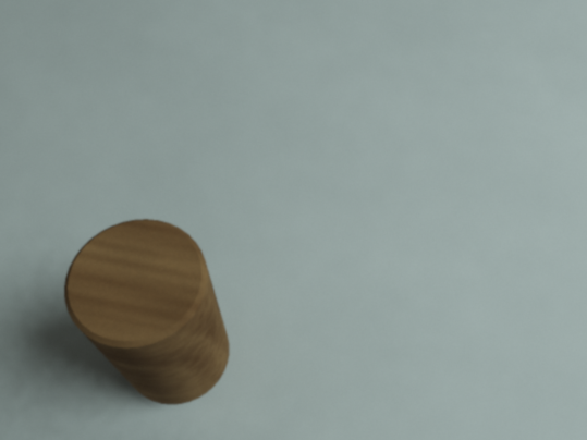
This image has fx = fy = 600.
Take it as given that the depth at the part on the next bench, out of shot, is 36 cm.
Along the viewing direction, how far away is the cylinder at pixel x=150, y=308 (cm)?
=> 15.1
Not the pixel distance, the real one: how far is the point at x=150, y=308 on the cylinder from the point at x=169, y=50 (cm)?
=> 16.7
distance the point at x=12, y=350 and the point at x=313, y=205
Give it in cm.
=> 12
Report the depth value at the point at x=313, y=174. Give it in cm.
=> 24.9
